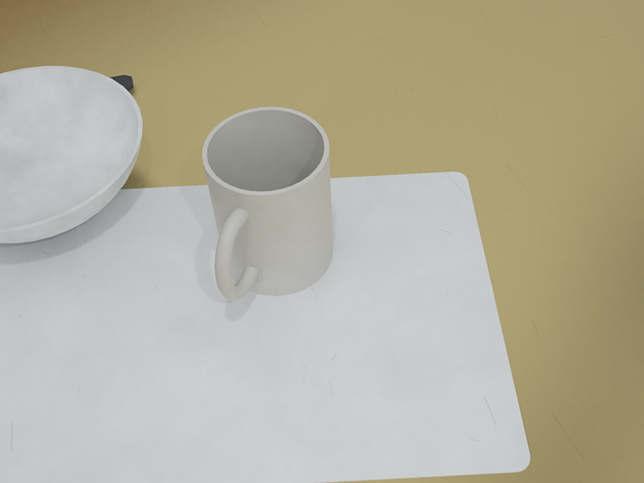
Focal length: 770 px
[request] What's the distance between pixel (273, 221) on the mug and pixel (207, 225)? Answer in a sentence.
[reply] Taking depth into account, pixel (273, 221) on the mug and pixel (207, 225) are 11.8 centimeters apart.
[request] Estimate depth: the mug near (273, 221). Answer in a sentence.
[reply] The z-distance from the camera to the mug near (273, 221) is 47.3 centimeters.
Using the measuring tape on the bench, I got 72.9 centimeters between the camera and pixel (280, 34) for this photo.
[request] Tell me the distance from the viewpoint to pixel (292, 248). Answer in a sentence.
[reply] The camera is separated from pixel (292, 248) by 49.7 centimeters.
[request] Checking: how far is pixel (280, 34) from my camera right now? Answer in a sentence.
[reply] Relative to the camera, pixel (280, 34) sits at a depth of 72.9 centimeters.
